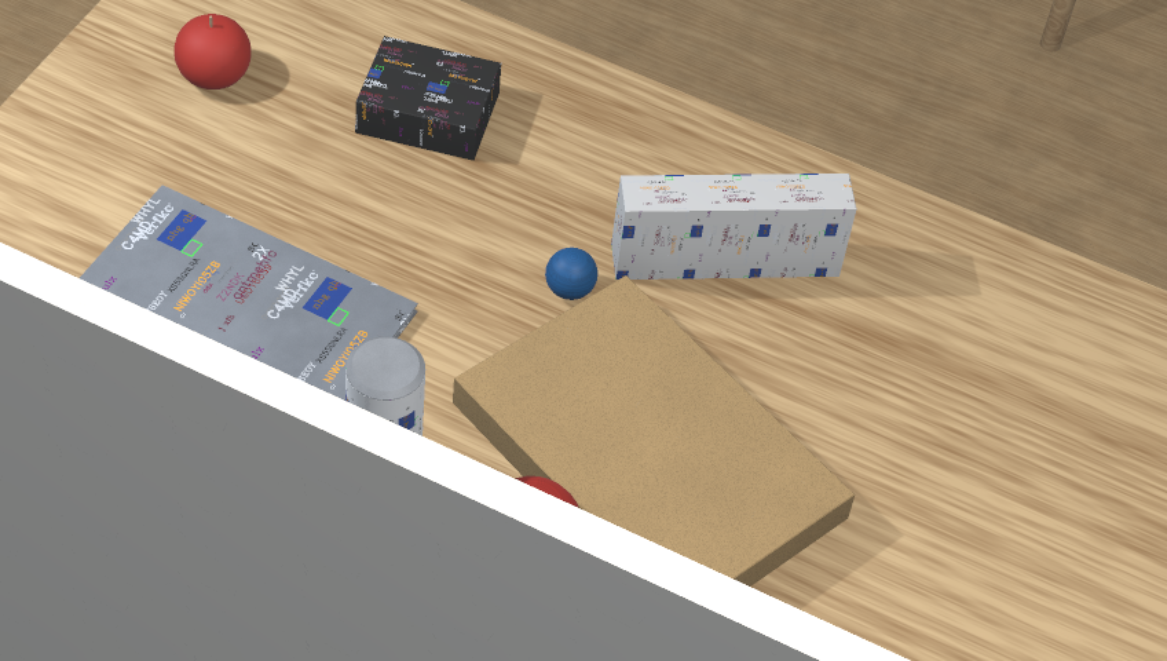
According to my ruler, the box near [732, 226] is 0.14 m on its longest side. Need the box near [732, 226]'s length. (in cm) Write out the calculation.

Physical span = 14.0 cm, as given
Answer: 14.0 cm
